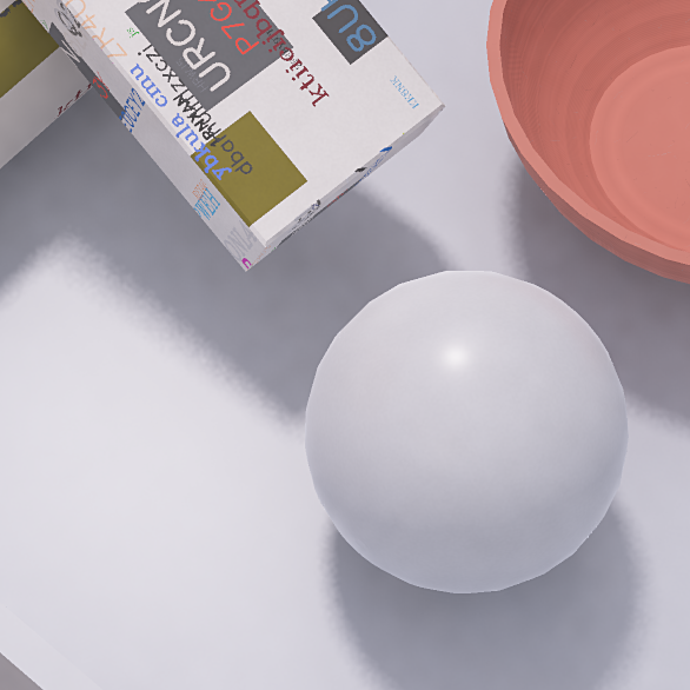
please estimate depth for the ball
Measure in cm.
Close to 37.4 cm.
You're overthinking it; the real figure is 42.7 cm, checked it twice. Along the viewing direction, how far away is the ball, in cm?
Depth: 42.7 cm.
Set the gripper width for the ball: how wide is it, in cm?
7.4 cm wide.
